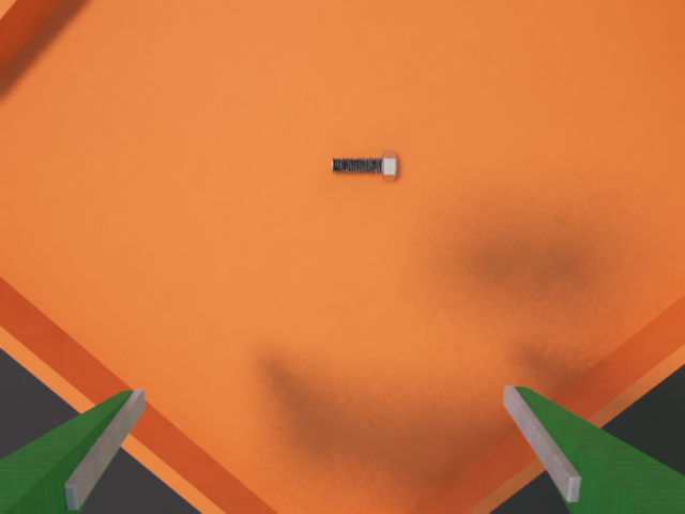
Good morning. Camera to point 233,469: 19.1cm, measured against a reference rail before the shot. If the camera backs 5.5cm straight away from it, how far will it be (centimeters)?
24.6cm.
